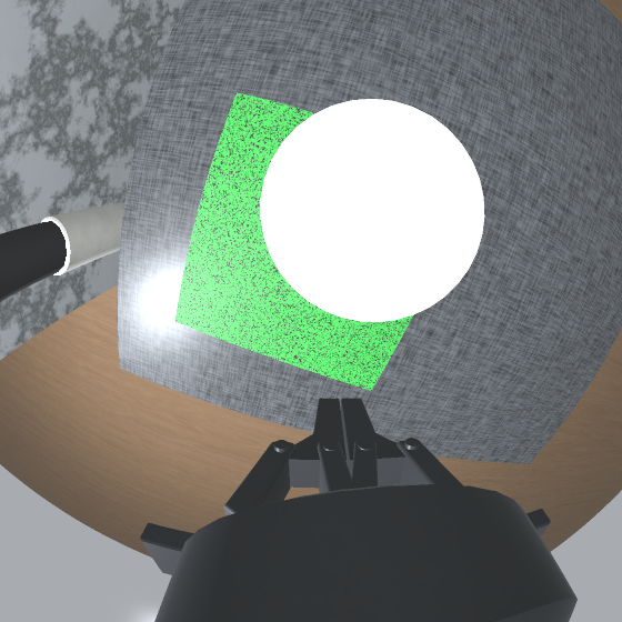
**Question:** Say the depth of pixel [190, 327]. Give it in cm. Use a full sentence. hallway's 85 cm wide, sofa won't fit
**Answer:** Pixel [190, 327] has a depth from the camera of 37.7 cm.

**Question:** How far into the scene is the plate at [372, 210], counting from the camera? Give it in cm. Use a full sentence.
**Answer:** The distance from the camera to the plate at [372, 210] is 30.5 cm.

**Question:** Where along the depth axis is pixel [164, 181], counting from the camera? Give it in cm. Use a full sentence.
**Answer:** The camera is separated from pixel [164, 181] by 30.6 cm.

